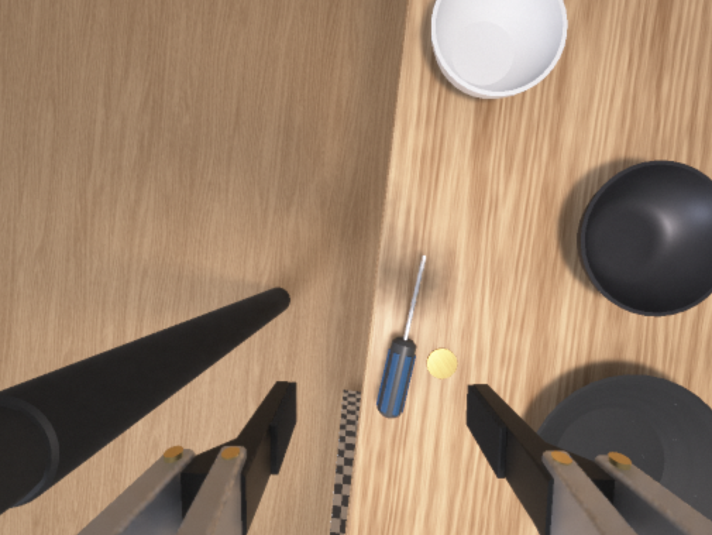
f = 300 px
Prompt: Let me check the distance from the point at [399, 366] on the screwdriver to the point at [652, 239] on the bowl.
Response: 228 millimeters

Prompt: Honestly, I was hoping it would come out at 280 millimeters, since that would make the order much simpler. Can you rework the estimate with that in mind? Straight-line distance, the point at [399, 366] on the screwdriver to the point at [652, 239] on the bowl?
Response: 228 millimeters

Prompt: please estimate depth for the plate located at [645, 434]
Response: 248 millimeters

